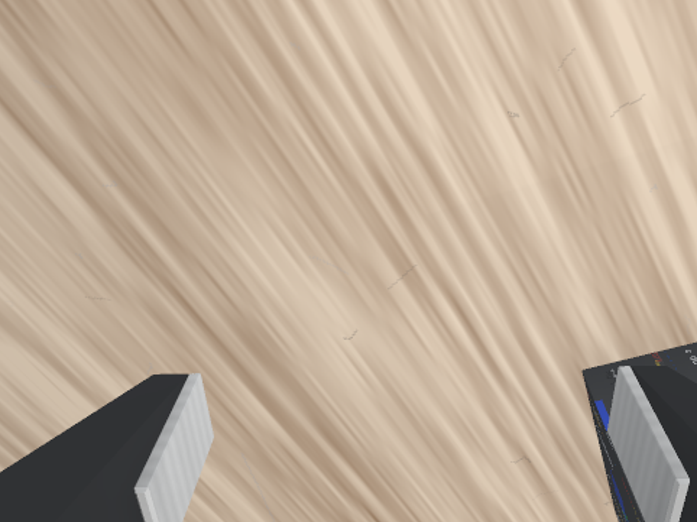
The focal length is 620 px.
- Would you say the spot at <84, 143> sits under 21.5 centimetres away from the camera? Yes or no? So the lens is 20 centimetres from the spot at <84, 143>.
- yes
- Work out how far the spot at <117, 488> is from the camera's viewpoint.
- 7.6 centimetres
